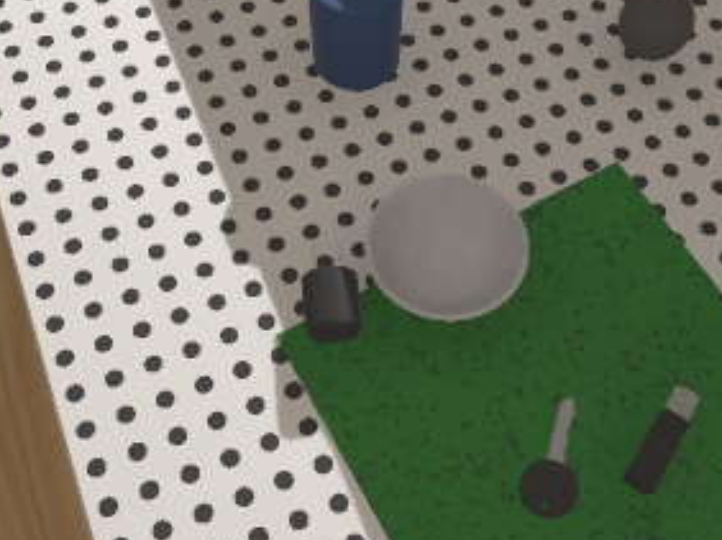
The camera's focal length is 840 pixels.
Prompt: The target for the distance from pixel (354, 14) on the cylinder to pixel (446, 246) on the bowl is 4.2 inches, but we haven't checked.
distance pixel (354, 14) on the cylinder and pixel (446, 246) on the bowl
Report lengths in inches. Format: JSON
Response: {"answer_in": 5.1}

